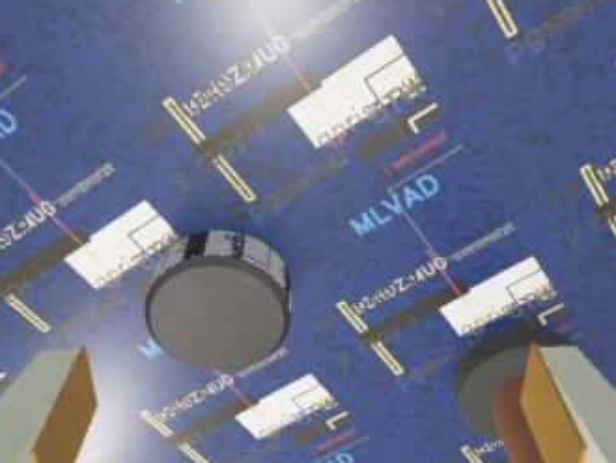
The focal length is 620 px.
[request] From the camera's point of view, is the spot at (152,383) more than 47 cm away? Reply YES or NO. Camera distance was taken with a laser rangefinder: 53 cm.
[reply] YES
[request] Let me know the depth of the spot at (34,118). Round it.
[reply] approximately 40 cm
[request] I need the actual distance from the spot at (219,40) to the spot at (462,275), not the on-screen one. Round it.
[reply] approximately 25 cm
